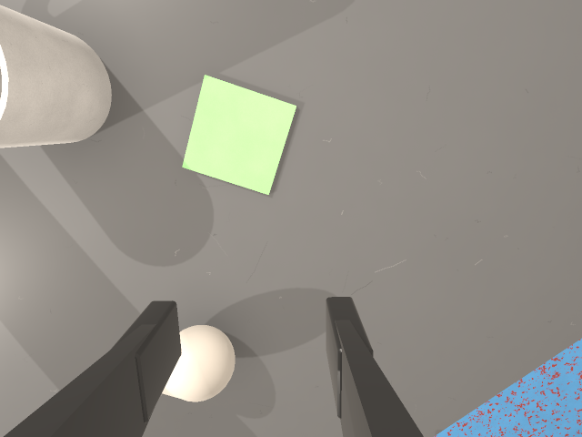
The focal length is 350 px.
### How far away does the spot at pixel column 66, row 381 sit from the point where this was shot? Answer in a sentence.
Its depth is about 0.317m.

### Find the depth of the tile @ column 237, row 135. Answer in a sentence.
It's roughly 0.257m from the lens.

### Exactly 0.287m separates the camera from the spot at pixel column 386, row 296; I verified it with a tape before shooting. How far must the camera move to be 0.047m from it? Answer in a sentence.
It works out to 0.24m.

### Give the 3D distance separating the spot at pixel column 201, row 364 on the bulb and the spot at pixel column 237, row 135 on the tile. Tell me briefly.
Straight line: 0.165m.

